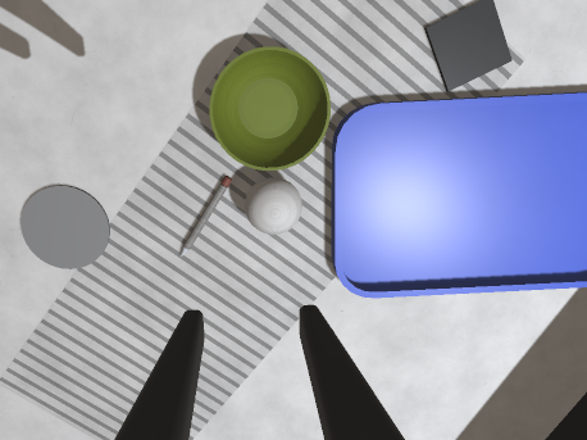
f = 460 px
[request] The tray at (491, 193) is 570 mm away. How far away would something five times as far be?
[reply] 2850 mm
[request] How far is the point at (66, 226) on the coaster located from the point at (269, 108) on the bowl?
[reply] roughly 276 mm
